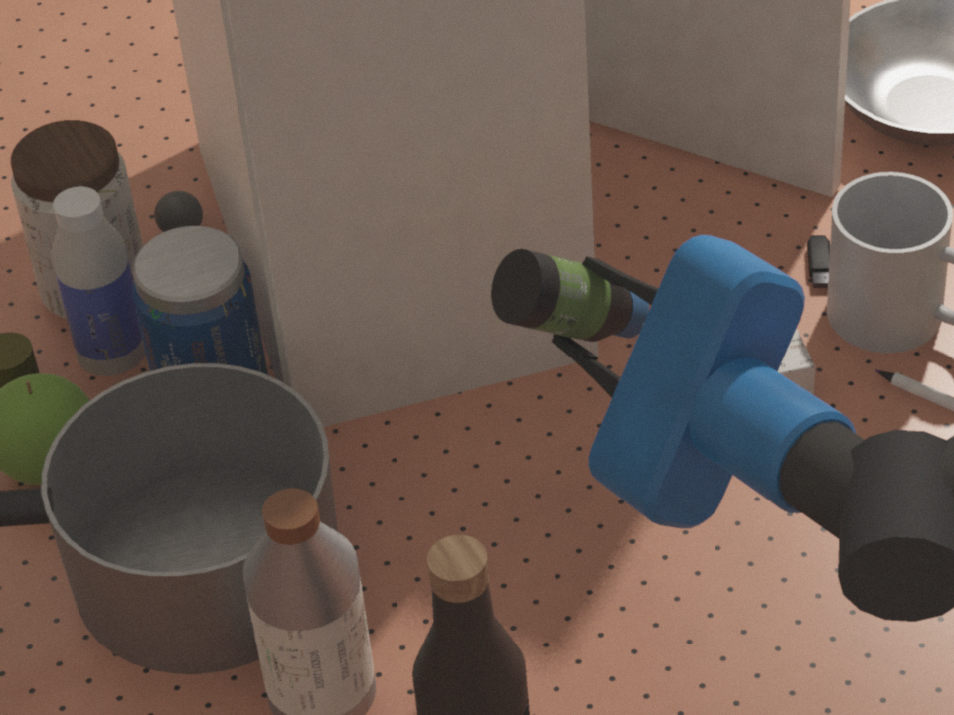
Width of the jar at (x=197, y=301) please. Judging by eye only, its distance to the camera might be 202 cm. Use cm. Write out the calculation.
Distance from the camera: about 155.8 cm
Edges: (137, 316), (254, 296)
Size in pixels = sqrt((254 - 137)^2 + (316 - 296)^2) = 119 px
Focal length: about 2480 px
Physical size = distance from the camera * size in pixels / focal length = 155.8 * 119 / 2480 = 7.5 cm
